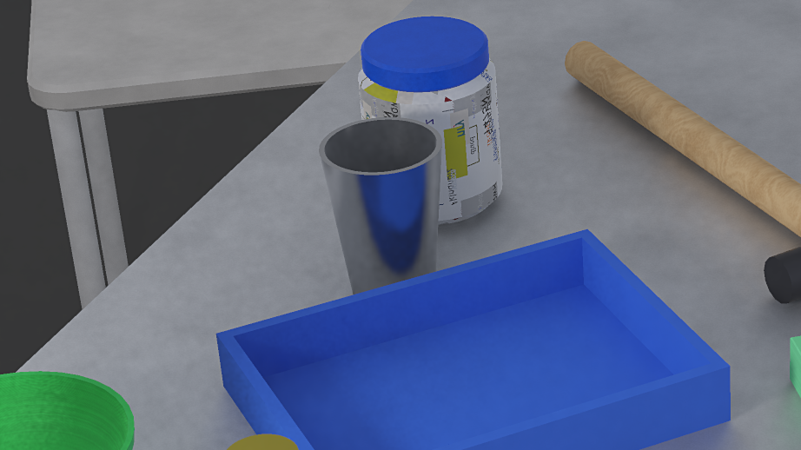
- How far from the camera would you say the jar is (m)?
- 1.33 meters
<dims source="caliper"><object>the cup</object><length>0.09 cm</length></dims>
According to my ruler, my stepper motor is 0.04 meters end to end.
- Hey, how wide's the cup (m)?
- 0.06 meters
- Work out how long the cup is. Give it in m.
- I think there's been a mix-up: it looks like 0.09 meters, not 0.09 cm.
